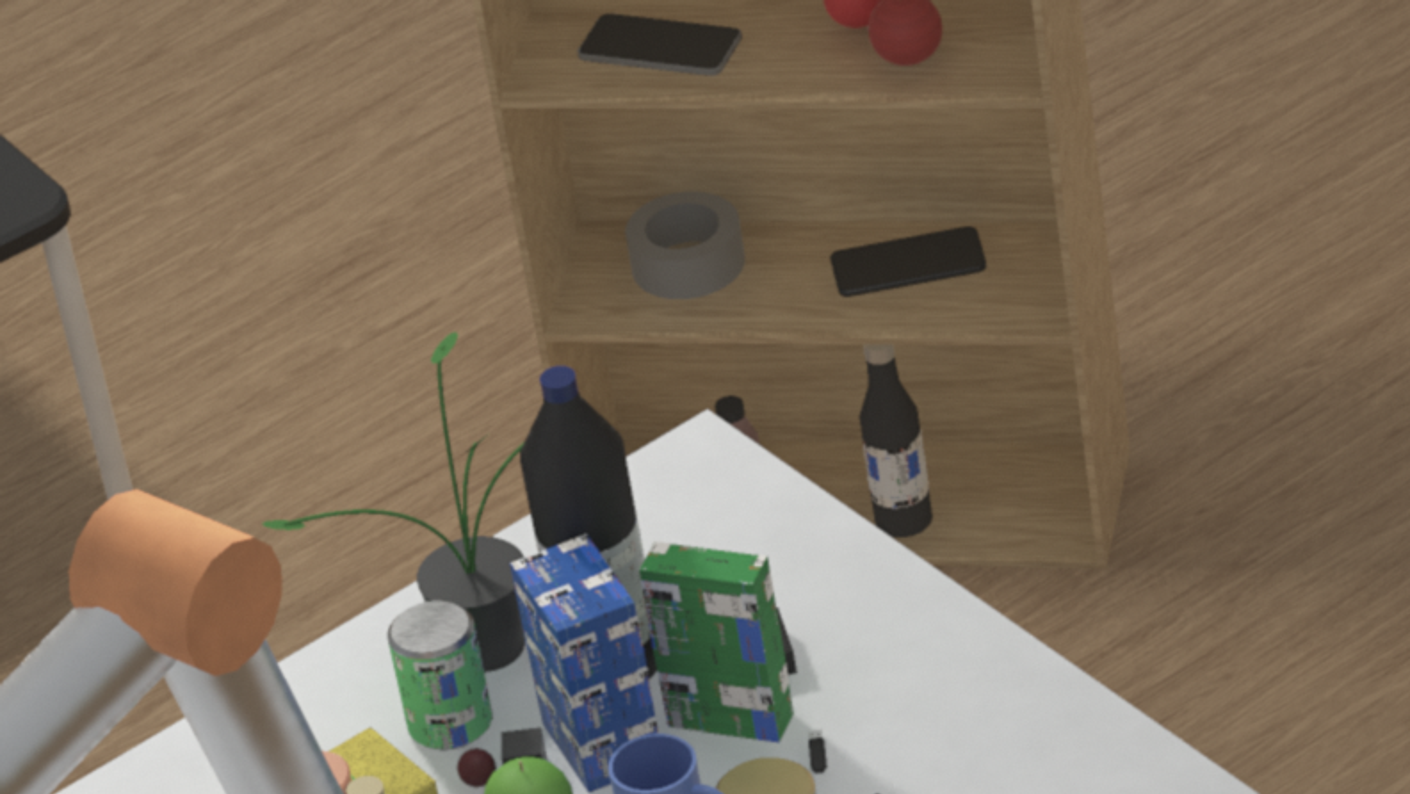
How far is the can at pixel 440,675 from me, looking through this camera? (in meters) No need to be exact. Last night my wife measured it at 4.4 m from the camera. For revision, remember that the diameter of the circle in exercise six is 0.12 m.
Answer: 4.4 m
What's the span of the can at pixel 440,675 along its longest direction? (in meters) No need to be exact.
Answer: Roughly 0.1 m
